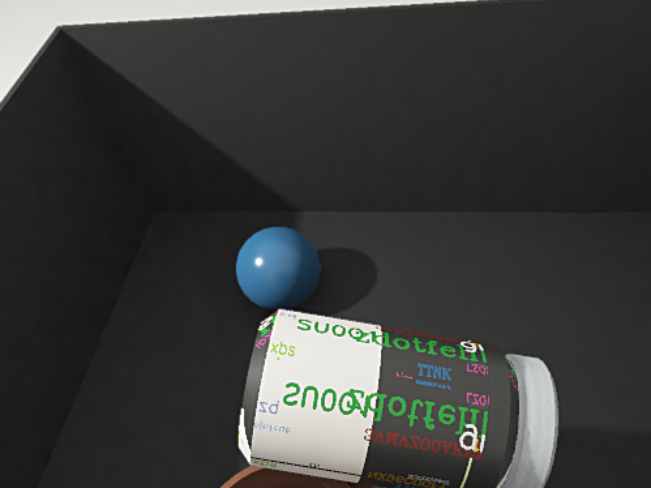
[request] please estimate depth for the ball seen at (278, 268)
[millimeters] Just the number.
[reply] 398
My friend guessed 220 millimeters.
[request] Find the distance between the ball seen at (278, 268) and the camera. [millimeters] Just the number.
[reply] 398
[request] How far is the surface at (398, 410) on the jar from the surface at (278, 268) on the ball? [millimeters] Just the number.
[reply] 184
